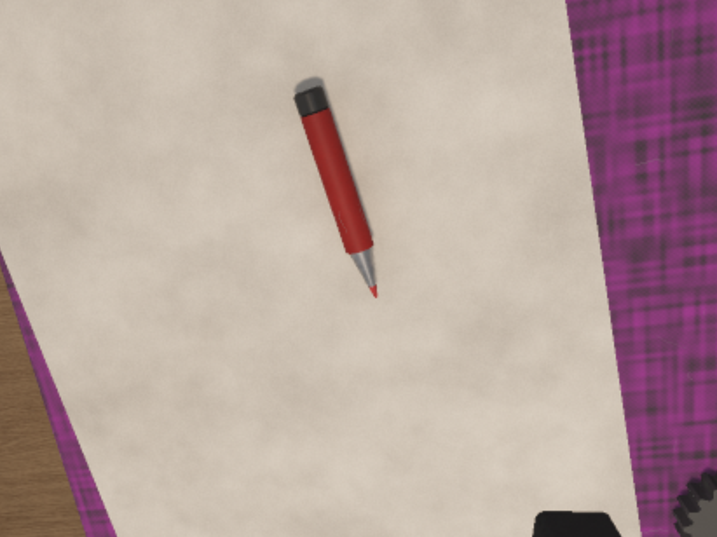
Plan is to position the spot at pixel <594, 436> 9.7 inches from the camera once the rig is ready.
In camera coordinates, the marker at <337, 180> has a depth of 11.2 inches.
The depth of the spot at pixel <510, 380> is 12.9 inches.
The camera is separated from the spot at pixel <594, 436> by 13.2 inches.
